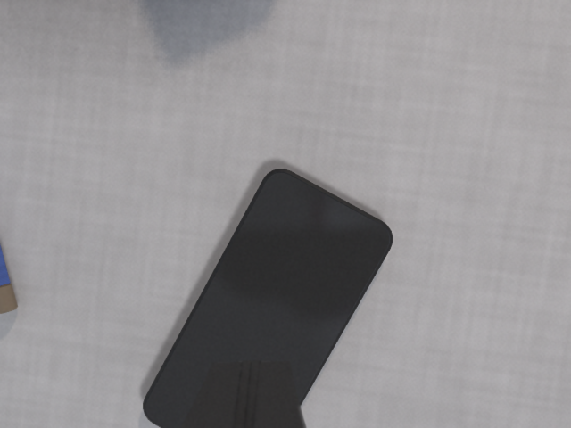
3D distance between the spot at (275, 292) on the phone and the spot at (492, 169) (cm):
12
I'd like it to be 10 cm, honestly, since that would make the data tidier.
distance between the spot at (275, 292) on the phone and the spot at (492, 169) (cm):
12
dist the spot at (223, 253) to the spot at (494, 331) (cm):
13
